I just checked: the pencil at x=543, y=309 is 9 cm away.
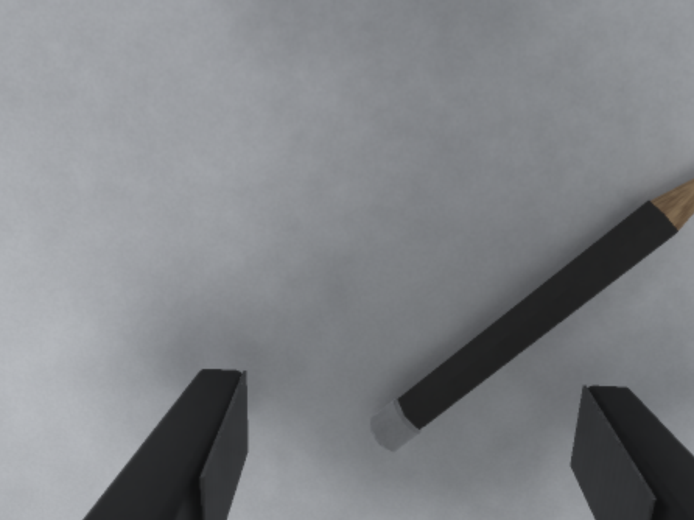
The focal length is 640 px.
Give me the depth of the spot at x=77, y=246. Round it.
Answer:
10 cm
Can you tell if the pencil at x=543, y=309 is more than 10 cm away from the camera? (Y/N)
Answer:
N
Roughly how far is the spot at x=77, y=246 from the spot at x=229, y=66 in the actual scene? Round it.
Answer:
4 cm
